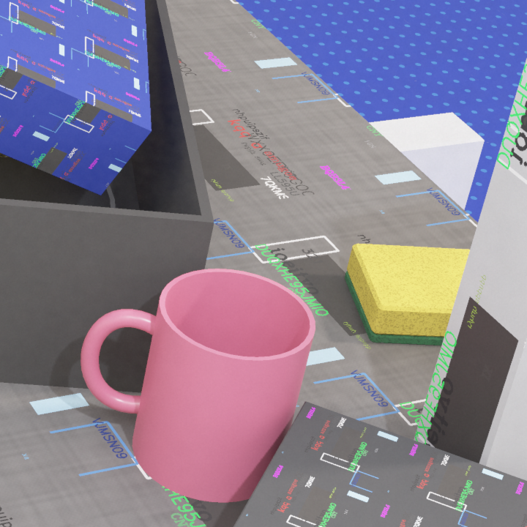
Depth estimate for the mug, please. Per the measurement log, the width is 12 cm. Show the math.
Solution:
Actual span ~ 12.0 cm, as given
Edge pixels: (81, 350), (295, 404)
Span in the image = sqrt((295 - 81)**2 + (404 - 350)**2) = 221 px
Focal length ~ 1920 px
Distance = focal length * actual span / span in the image = 1920 * 12.0 / 221 = 104.3 cm
